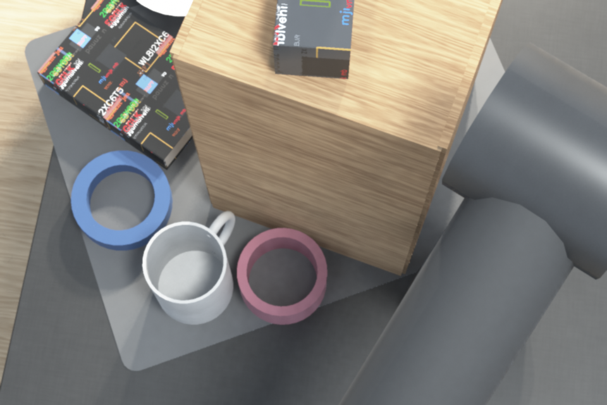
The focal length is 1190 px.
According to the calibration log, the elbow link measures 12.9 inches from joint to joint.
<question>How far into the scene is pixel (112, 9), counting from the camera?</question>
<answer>Around 54.1 inches.</answer>
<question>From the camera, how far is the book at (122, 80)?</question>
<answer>Around 53.1 inches.</answer>
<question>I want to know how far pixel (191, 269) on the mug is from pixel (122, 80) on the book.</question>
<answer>Around 9 inches.</answer>
